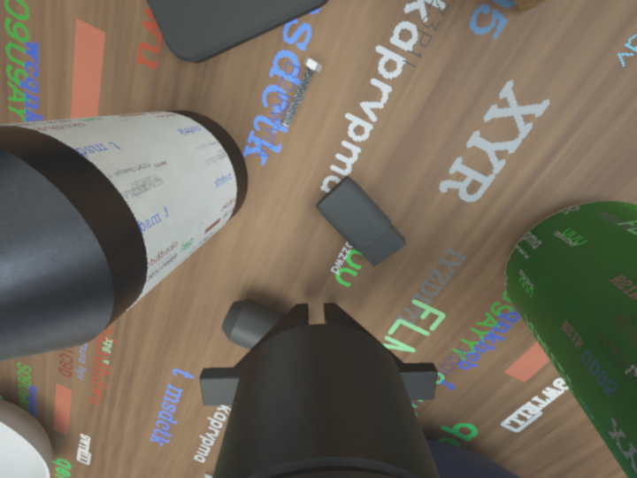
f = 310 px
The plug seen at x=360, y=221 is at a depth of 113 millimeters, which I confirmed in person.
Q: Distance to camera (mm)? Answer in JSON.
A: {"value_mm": 113}
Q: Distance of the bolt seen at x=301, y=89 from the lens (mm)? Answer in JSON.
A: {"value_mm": 104}
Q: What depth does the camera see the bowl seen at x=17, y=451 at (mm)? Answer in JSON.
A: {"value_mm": 243}
